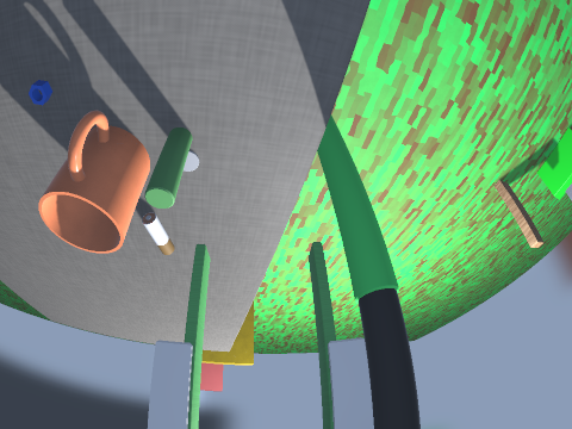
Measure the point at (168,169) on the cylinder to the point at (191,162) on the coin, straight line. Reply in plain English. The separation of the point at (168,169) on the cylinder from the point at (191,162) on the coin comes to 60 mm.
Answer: It comes to 60 mm.
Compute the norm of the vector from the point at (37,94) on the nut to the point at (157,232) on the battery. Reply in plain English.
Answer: 184 mm
